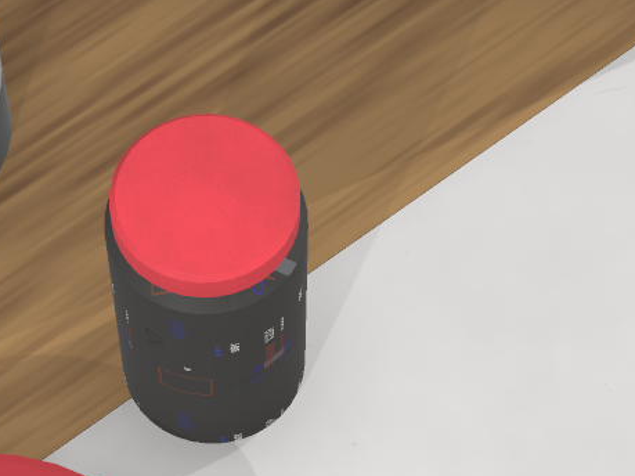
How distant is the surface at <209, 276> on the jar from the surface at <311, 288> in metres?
Approx. 0.156 metres

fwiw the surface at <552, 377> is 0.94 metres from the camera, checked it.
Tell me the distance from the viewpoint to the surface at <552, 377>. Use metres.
0.94 metres

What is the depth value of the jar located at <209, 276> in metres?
Approx. 0.804 metres

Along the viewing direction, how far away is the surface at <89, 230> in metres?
Approx. 0.964 metres

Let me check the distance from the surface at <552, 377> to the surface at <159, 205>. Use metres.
Approx. 0.198 metres

